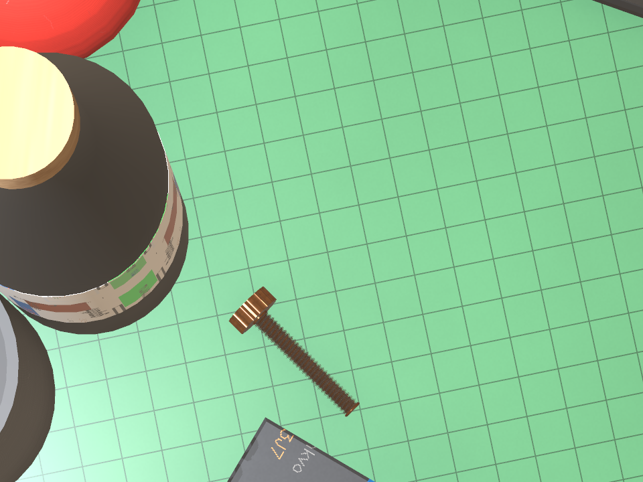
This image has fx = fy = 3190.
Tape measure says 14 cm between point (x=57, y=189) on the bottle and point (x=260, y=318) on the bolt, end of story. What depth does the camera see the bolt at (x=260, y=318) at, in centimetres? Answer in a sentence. The z-distance from the camera to the bolt at (x=260, y=318) is 67.7 cm.
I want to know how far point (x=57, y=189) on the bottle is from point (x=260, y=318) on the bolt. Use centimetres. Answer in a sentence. Taking depth into account, point (x=57, y=189) on the bottle and point (x=260, y=318) on the bolt are 14 cm apart.
